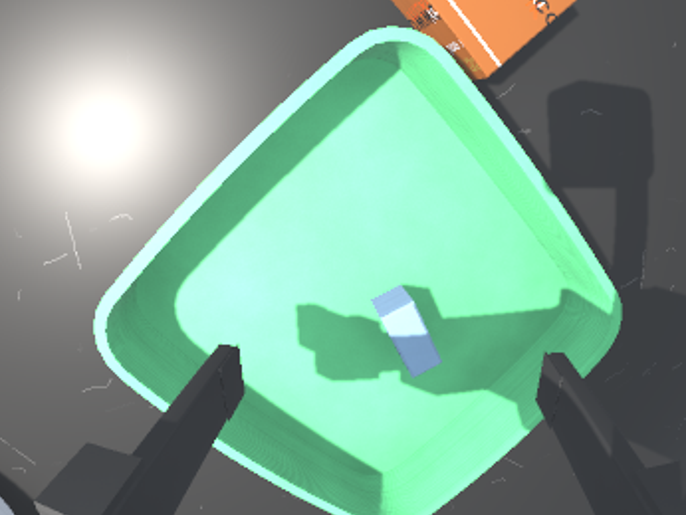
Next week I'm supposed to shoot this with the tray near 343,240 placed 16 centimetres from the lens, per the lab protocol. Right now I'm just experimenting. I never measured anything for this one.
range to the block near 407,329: 20 centimetres
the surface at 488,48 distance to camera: 16 centimetres
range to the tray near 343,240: 21 centimetres
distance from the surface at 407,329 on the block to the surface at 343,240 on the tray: 5 centimetres
